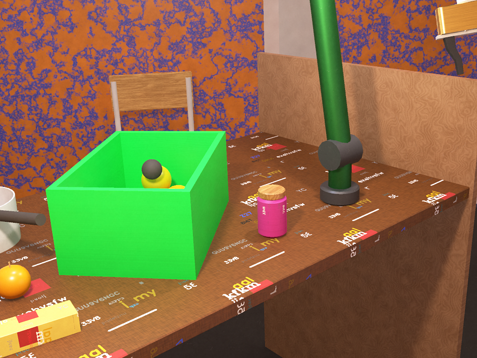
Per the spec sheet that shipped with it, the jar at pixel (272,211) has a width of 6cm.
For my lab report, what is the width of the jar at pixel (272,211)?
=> 6cm wide.
